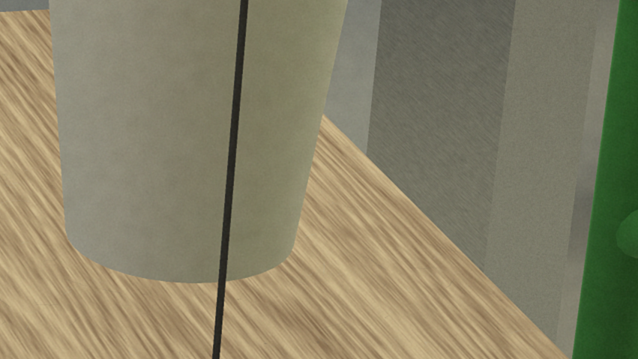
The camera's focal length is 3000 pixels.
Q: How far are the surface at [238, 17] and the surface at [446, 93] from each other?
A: 1.53 m
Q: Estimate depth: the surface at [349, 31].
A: 3.26 m
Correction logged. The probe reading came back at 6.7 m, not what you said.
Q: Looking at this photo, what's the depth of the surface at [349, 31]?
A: 6.7 m
